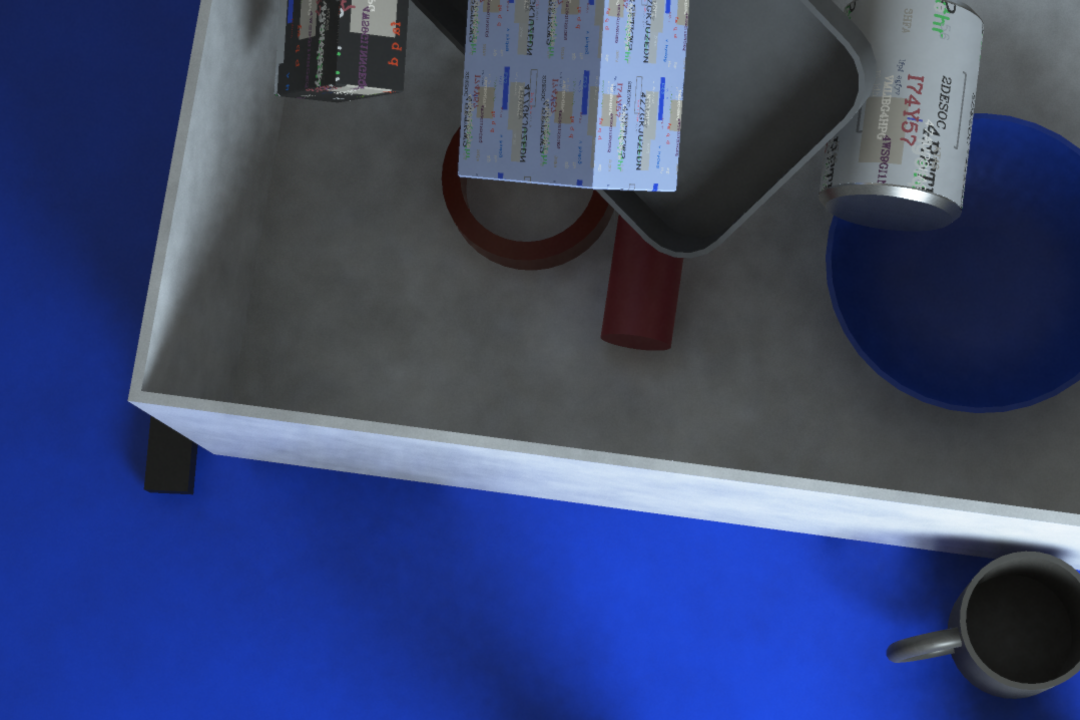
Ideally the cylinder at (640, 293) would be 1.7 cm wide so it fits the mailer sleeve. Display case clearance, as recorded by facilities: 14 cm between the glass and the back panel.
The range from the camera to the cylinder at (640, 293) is 123.3 cm.
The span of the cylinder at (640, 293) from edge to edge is 3.8 cm.
